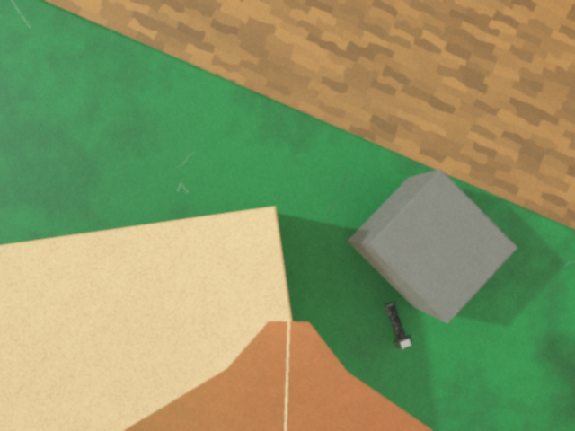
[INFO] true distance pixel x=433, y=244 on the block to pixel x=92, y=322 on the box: 15.3 cm
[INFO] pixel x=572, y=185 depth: 128.7 cm
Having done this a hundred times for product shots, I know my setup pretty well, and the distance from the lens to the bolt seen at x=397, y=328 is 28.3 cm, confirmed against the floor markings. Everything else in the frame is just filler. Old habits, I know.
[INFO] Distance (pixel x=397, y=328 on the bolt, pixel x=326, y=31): 108.1 cm
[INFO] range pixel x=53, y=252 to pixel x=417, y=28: 122.8 cm
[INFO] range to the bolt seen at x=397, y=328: 28.3 cm
